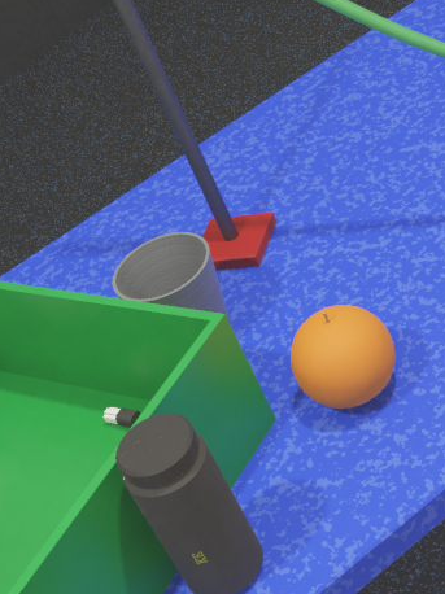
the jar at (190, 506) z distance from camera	34 inches
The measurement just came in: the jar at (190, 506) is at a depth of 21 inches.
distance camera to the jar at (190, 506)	21 inches
